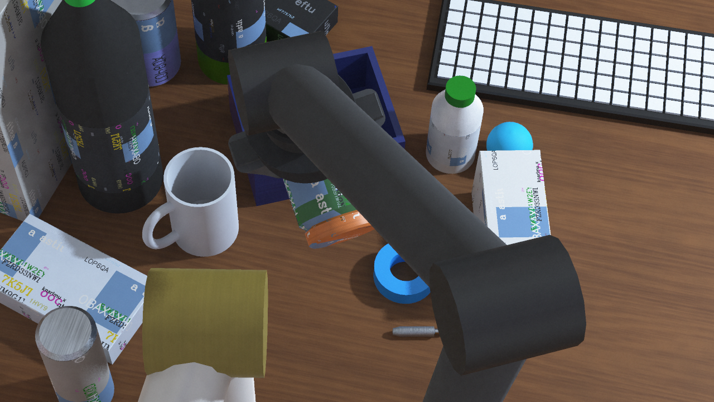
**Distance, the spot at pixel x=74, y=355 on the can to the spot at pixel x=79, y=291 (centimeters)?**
Approx. 15.4 cm

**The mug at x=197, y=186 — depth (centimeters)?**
Approx. 139.4 cm

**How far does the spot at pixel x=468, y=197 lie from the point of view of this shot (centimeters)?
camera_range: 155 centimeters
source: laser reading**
155 cm

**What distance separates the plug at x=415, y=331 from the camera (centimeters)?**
Approx. 145 cm

